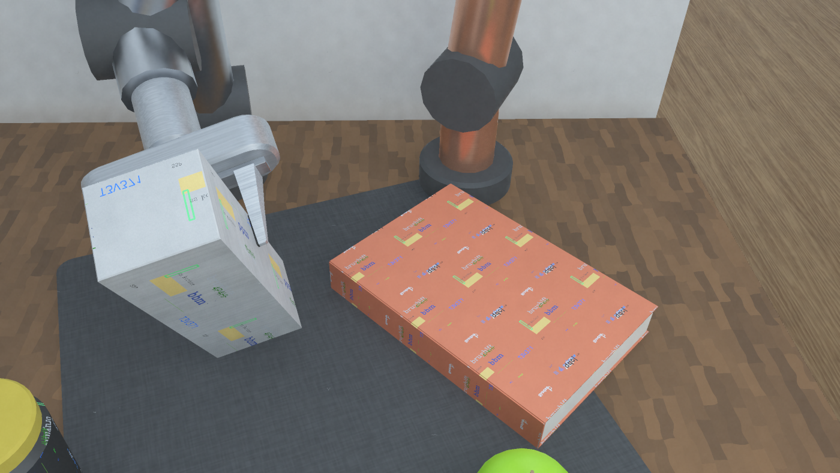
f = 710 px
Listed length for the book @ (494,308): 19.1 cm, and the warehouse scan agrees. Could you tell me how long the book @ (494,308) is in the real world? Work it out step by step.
Physical size ~ 19.1 cm (as stated)
So the length is 19.1 cm.
